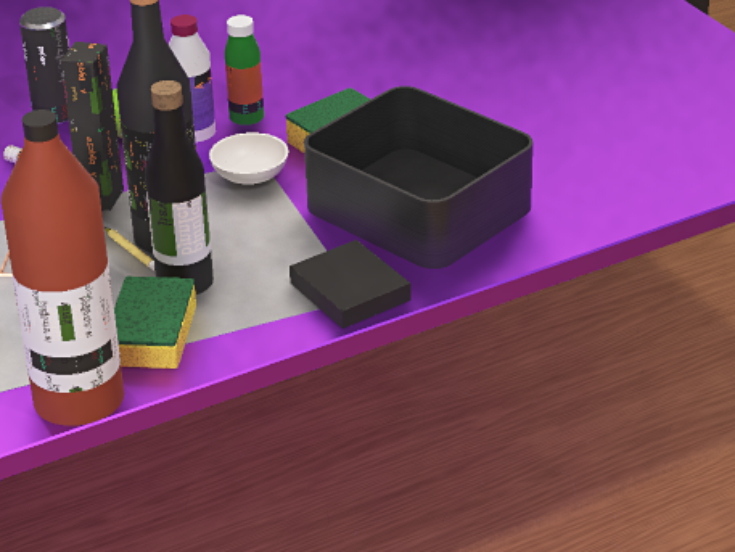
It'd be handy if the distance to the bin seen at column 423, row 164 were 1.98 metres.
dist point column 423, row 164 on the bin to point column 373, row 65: 0.25 metres.
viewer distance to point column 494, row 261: 2.05 metres.
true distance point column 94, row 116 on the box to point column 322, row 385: 0.91 metres.
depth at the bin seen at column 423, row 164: 2.21 metres.
